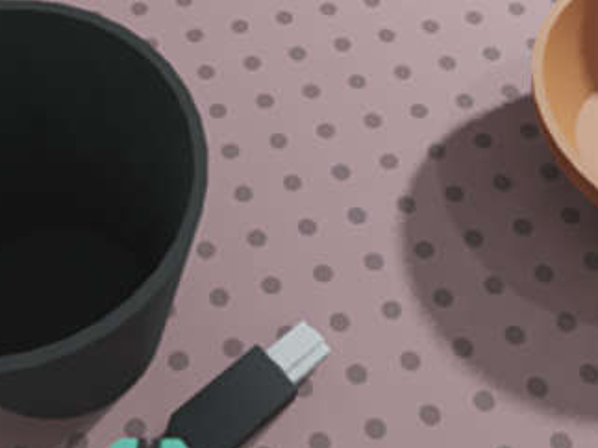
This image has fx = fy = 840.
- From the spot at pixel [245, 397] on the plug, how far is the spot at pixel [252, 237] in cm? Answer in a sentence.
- My estimate is 5.6 cm.
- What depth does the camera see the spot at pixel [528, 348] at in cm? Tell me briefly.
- Roughly 25.8 cm.
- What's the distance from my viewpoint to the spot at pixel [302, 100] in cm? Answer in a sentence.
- It's 29.1 cm away.
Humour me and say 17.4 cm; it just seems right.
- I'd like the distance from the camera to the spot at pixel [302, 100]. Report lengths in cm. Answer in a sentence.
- I'd say 29.1 cm.
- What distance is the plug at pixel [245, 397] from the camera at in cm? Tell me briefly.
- Approximately 23 cm.
